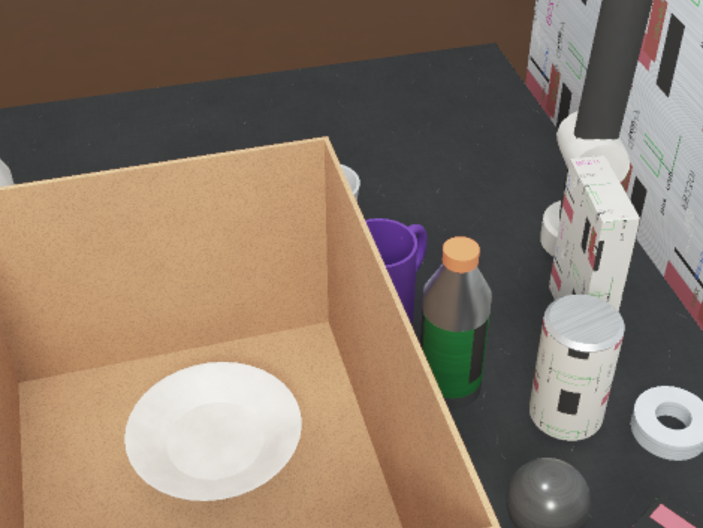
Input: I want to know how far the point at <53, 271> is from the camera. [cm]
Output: about 88.5cm
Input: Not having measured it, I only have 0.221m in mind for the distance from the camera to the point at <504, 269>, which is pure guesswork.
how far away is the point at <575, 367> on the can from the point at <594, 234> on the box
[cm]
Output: about 12.9cm
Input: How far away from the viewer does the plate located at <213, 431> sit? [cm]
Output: about 91cm
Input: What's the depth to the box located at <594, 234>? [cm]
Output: about 90.2cm
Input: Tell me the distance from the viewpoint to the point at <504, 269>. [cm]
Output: about 107.5cm
